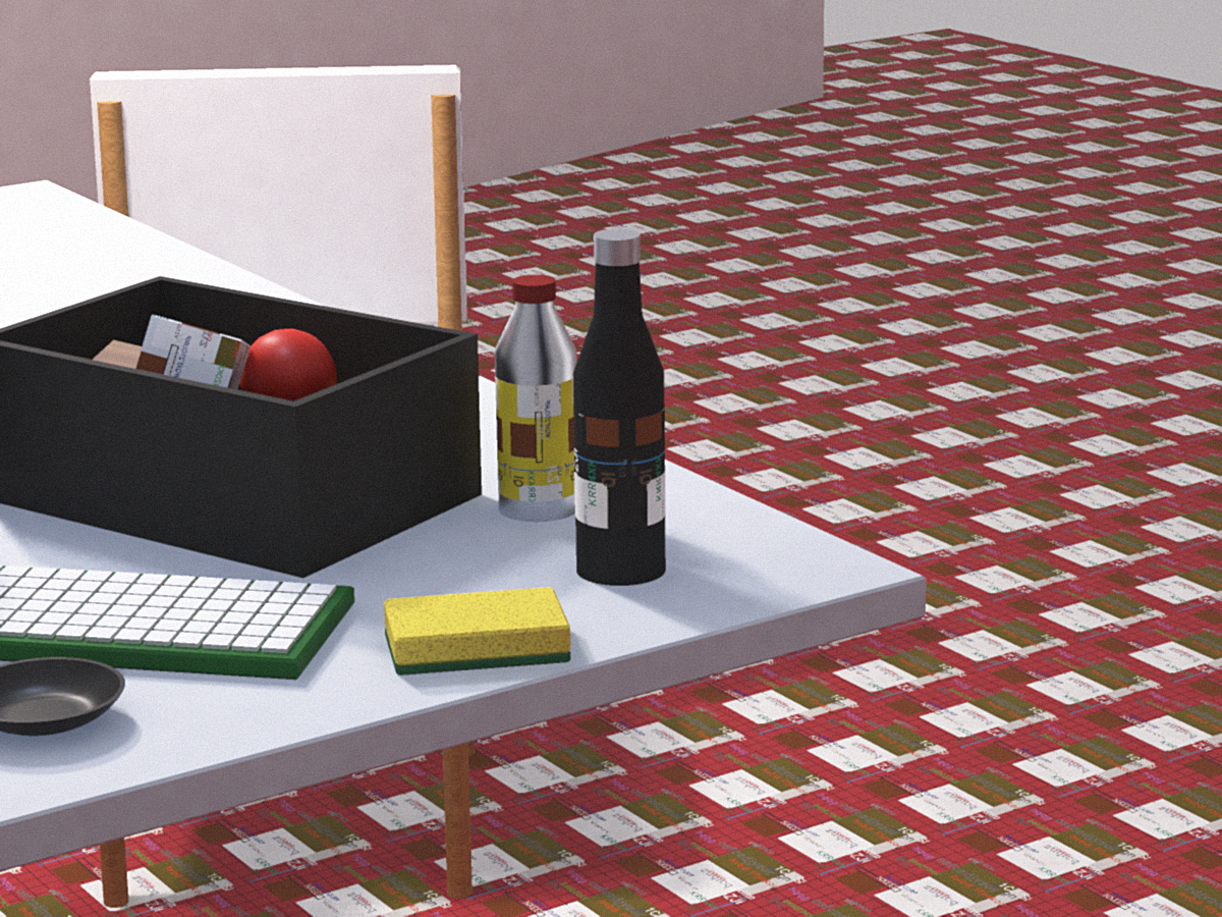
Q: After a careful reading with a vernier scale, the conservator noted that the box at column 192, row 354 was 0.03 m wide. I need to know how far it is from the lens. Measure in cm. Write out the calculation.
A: Physical span ~ 3.0 cm (as stated)
Endpoints: (187, 378), (201, 328)
Apparent span = sqrt((201 - 187)**2 + (378 - 328)**2) = 52 px
Focal length ~ 3070 px
Depth = focal length * physical span / apparent span = 3070 * 3.0 / 52 = 177.1 cm
